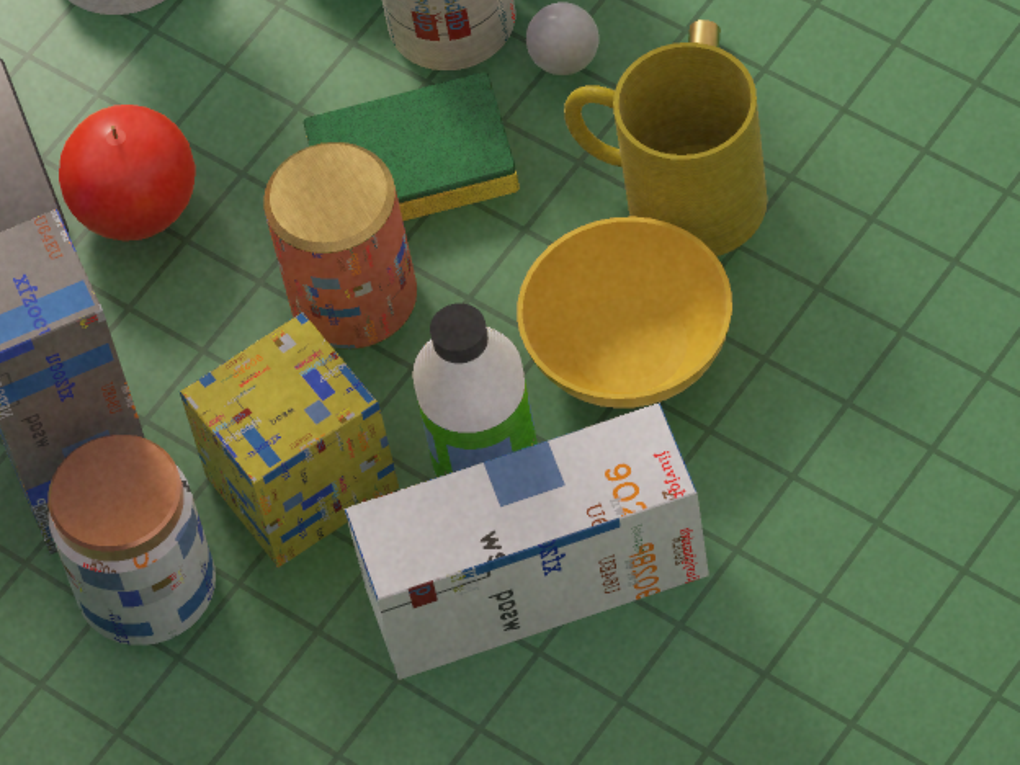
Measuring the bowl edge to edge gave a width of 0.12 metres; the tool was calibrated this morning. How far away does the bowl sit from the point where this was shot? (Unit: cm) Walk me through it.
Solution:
True span = 12.0 cm (given)
Endpoints: (517, 313), (731, 313)
Span in pixels = 731 - 517 = 214 px
Focal length ≈ 4600 px
Distance from the camera = focal length * true span / span in pixels = 4600 * 12.0 / 214 = 257.9 cm
